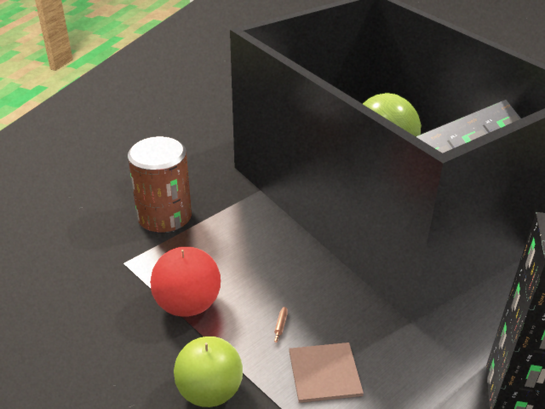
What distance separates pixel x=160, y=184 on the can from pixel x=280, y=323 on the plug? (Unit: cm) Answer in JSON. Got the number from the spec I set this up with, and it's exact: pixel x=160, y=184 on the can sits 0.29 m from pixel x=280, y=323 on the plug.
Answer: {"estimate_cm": 29}
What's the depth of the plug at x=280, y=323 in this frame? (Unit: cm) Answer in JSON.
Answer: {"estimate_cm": 90.1}
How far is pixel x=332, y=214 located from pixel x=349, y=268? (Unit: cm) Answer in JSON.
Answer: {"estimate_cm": 9}
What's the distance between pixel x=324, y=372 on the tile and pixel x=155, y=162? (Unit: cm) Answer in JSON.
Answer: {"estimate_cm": 40.7}
